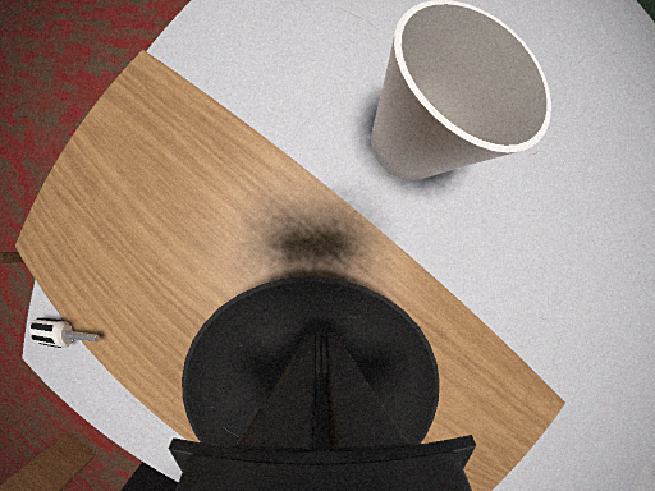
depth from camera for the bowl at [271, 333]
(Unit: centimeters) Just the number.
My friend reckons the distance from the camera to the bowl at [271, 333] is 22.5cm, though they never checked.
19.8

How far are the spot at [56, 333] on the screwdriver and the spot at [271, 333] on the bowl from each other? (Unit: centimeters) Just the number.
18.9

